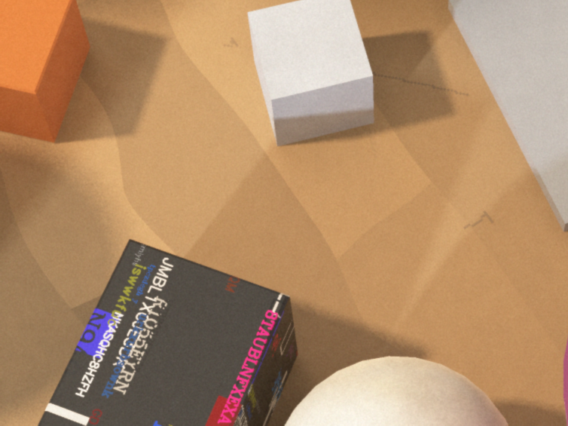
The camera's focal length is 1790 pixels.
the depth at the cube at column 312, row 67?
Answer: about 45.1 centimeters
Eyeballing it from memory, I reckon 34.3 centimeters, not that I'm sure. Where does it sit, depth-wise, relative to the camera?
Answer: about 45.1 centimeters
